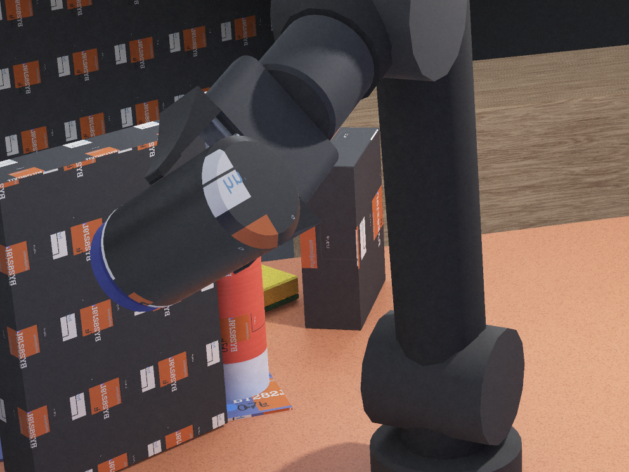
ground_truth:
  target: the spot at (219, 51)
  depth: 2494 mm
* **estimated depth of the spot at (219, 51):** 2494 mm
